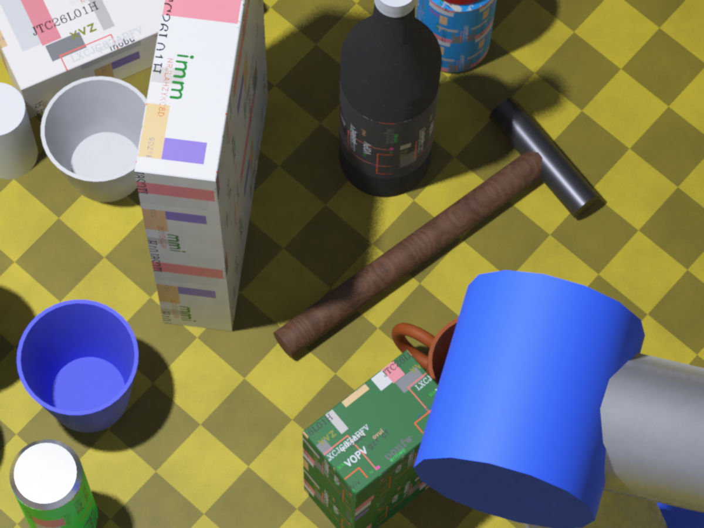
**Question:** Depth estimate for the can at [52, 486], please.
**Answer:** Around 1.7 meters

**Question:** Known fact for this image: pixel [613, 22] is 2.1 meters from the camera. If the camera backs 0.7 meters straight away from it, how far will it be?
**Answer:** 2.8 meters

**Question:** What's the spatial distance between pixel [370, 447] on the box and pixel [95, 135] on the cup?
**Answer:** Around 0.44 meters

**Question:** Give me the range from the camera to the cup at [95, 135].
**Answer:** Around 2.05 meters

